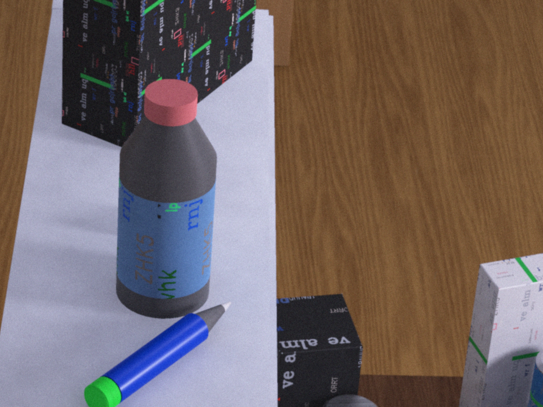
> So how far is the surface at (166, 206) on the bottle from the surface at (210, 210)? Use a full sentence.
As the crow flies, the surface at (166, 206) on the bottle to the surface at (210, 210) is 0.03 m.
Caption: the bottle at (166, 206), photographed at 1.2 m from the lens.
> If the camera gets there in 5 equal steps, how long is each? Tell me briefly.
That would be 0.24 m.
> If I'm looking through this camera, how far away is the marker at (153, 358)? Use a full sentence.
Along the camera's viewing axis, the marker at (153, 358) is 1.19 m out.
